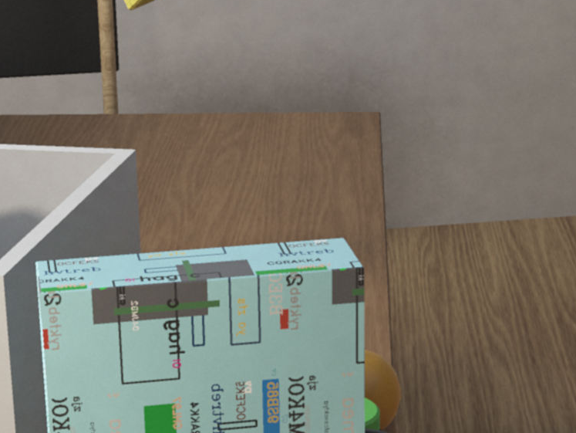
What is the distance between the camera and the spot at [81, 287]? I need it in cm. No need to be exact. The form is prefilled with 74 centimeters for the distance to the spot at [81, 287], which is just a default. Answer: It's about 89 centimeters away.
